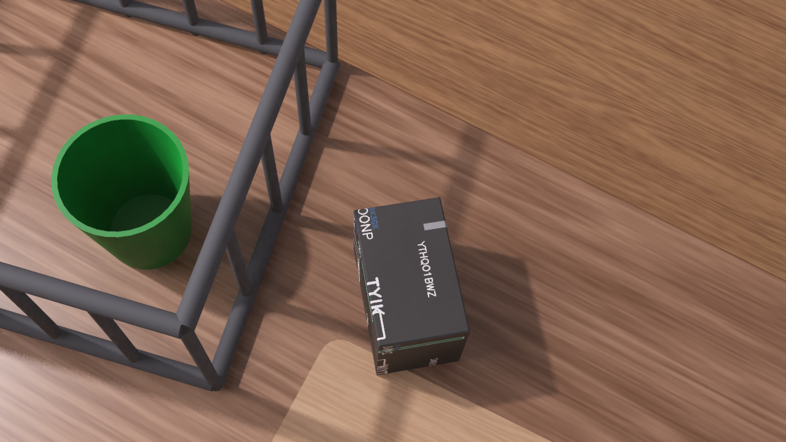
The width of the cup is 8.4 cm.
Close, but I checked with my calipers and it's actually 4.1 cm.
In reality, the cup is 4.1 cm wide.
